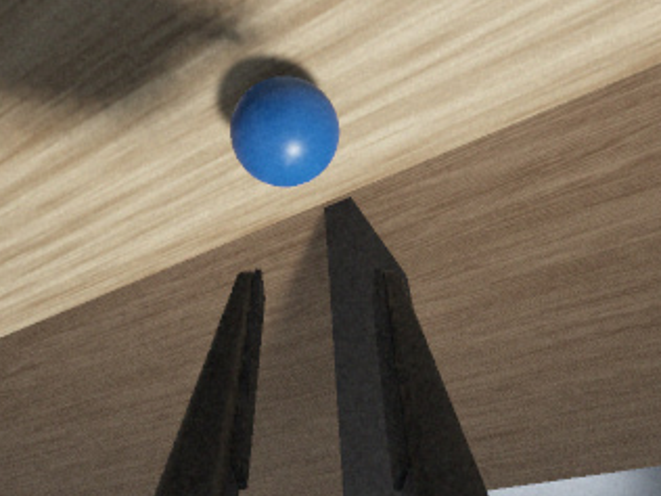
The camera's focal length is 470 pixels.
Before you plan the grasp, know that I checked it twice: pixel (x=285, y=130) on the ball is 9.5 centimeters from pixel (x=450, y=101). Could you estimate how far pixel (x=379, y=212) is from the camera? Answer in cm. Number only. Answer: 177.4
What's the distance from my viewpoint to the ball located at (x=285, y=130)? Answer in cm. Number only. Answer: 18.7
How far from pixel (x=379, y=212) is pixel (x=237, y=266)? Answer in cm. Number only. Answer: 65.7
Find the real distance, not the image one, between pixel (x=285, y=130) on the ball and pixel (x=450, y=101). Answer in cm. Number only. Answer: 9.5
